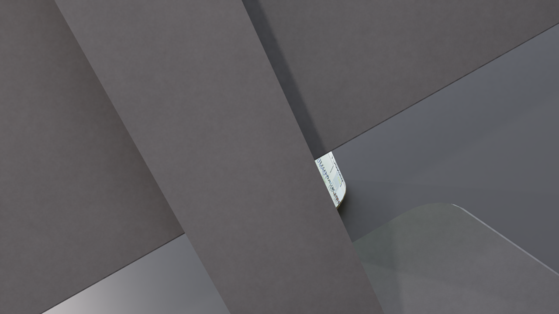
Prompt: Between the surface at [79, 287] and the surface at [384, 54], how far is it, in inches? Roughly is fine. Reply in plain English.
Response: They're about 6 inches apart.

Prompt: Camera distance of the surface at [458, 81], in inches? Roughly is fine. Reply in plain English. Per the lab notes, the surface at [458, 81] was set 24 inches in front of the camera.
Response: That's 24 inches.

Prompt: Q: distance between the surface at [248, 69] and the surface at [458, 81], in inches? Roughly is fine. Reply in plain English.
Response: 14 inches

